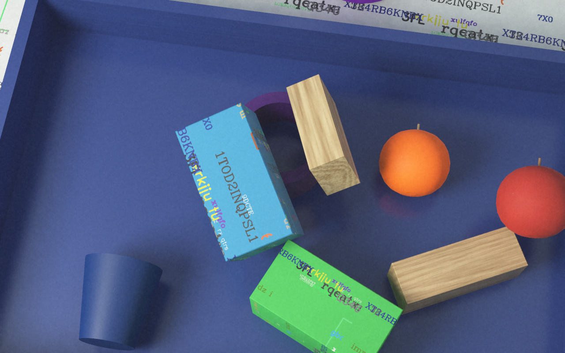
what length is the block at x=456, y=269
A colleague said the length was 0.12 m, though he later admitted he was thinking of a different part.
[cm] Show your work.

Depth ≈ 90.2 cm
Edges: (392, 290), (521, 248)
Size in the image = √((521 − 392)² + (290 − 248)²) = 136 px
Focal length ≈ 930 px
Actual size = depth × size in the image / focal length = 90.2 × 136 / 930 = 13.2 cm
